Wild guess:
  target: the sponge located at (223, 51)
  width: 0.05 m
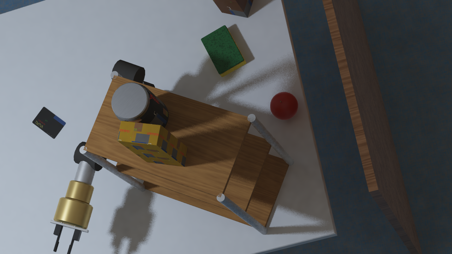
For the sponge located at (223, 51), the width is 0.08 m.
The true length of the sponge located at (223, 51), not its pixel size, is 0.12 m.
